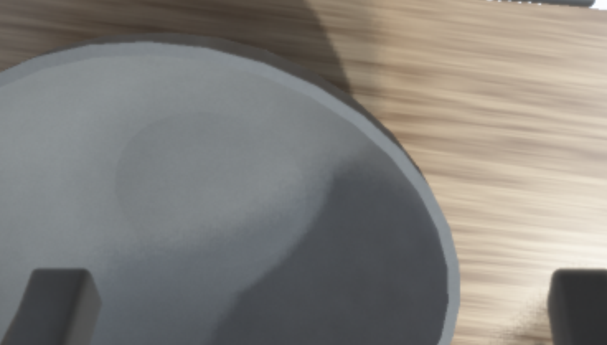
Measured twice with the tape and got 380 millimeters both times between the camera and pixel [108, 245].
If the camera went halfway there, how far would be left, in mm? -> 190
